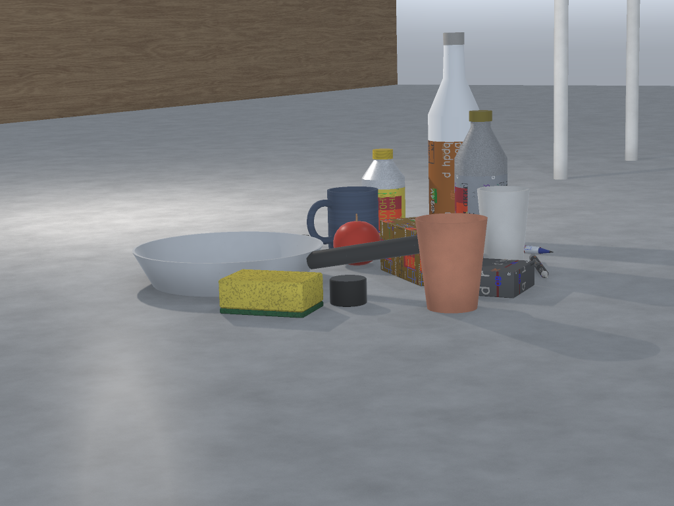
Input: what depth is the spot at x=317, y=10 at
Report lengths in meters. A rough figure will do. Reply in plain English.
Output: That's 6.2 m.
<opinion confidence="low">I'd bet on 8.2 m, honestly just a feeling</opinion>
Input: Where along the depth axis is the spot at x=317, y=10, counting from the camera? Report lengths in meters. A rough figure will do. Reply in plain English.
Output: Its depth is about 6.2 m.
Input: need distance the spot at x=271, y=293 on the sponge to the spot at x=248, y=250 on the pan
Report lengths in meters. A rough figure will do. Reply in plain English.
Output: About 0.3 m apart.
